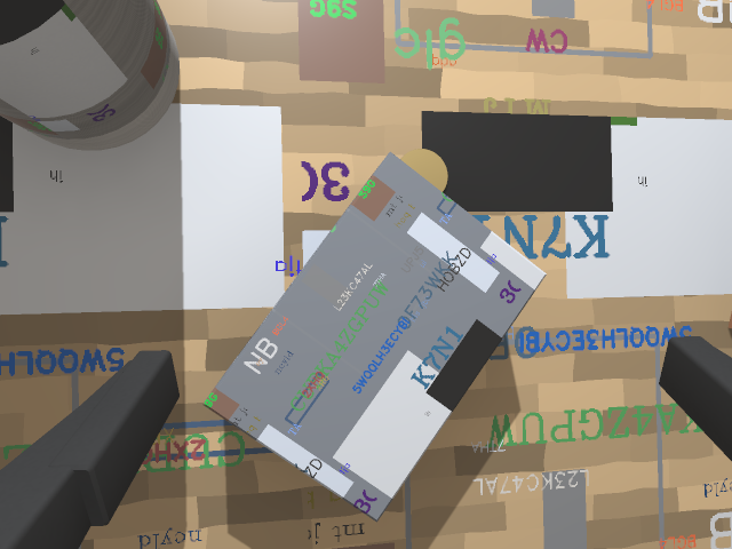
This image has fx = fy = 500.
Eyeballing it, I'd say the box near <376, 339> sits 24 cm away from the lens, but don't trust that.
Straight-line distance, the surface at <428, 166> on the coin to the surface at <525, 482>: 13.2 cm.
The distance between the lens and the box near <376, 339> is 15.1 cm.
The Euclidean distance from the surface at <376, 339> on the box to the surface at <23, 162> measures 13.9 cm.
